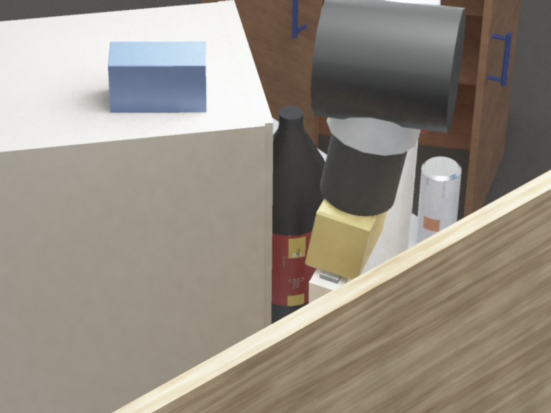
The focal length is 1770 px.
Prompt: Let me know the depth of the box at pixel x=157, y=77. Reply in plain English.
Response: I'd say 1.72 m.

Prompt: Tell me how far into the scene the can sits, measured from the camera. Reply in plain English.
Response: 2.36 m.

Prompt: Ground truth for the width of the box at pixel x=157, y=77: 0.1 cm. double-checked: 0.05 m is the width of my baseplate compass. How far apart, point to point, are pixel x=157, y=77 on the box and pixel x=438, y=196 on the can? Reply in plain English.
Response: Somewhere around 0.72 m.

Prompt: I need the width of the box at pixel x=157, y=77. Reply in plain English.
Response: About 0.1 m, going by the photo. Is 0.1 cm a typo?

